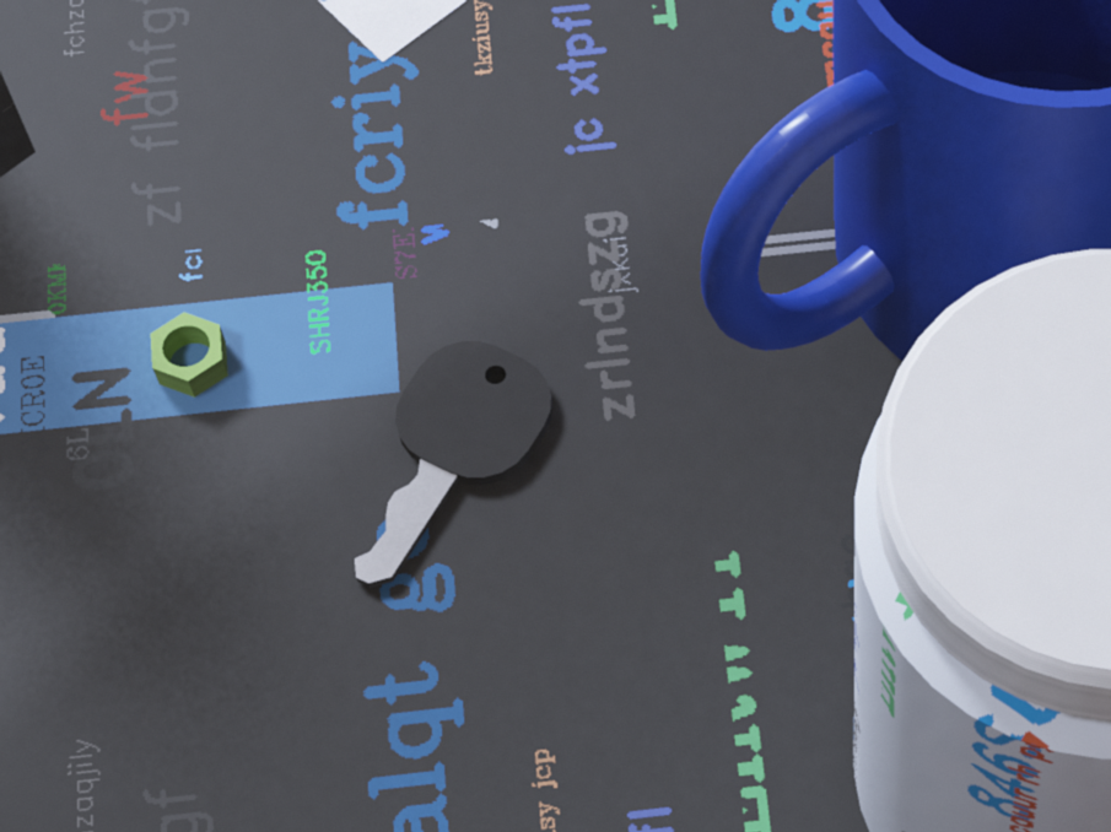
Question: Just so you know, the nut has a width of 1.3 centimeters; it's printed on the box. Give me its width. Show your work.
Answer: True size ≈ 1.3 cm (your figure)
So the width is 1.3 cm.
